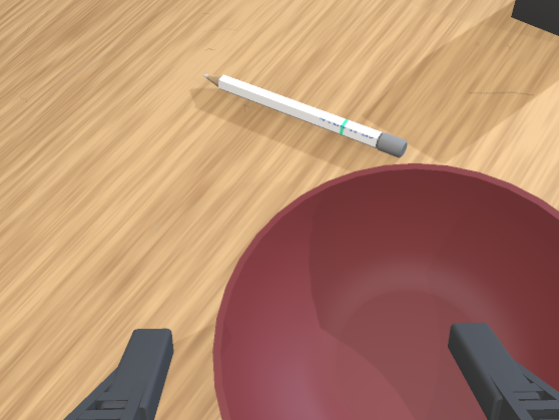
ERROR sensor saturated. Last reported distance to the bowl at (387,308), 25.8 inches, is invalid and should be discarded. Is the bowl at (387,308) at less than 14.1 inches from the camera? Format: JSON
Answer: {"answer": true}
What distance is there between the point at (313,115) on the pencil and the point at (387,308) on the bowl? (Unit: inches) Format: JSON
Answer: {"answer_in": 4.5}
